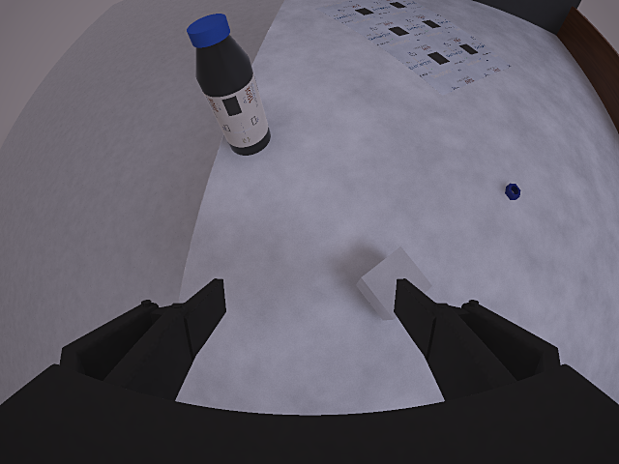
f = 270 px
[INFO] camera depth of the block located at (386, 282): 18.4 centimetres
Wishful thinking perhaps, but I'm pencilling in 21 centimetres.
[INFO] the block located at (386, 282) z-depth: 18.4 centimetres
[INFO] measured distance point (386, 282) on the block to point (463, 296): 9 centimetres
